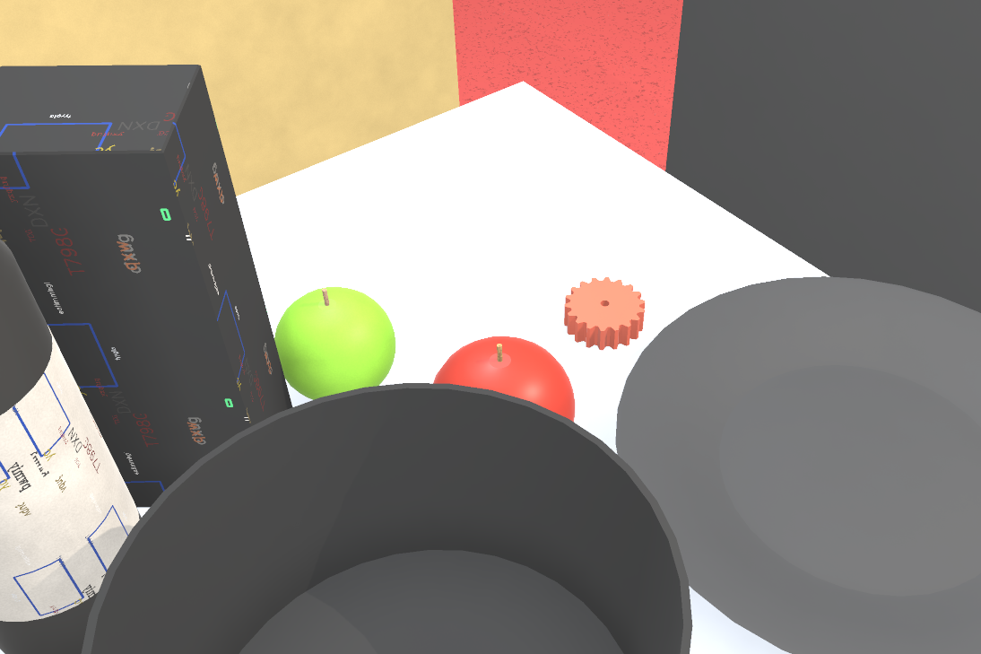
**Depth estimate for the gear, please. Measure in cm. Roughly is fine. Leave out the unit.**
58

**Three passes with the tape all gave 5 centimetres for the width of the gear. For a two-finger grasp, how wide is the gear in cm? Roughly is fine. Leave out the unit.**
5

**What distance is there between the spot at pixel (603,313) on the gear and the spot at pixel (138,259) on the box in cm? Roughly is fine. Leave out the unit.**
29

